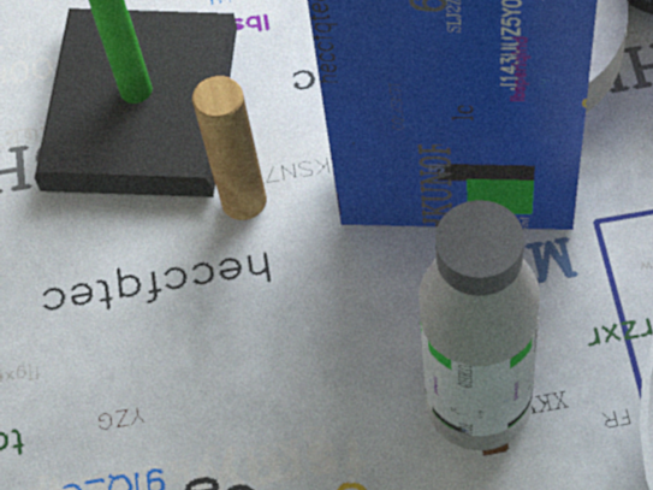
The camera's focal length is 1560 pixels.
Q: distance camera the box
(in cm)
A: 56.9 cm
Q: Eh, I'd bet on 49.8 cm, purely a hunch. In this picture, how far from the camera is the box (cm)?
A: 56.9 cm
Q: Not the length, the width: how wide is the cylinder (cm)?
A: 2 cm
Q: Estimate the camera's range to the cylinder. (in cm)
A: 63.3 cm
